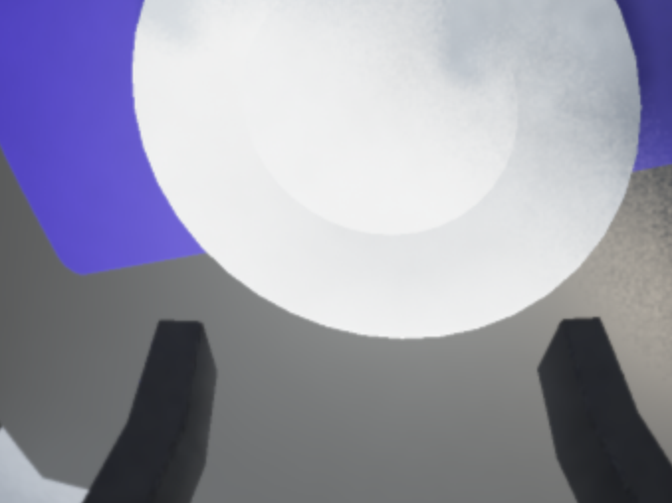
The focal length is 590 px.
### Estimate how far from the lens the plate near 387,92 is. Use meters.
The plate near 387,92 is at a depth of 0.18 m.

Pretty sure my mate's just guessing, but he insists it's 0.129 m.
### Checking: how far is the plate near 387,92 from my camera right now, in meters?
The distance between the lens and the plate near 387,92 is 0.18 m.

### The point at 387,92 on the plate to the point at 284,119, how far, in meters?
The direct distance between the point at 387,92 on the plate and the point at 284,119 works out to 0.038 m.

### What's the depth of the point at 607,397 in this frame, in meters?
The range from the camera to the point at 607,397 is 0.101 m.

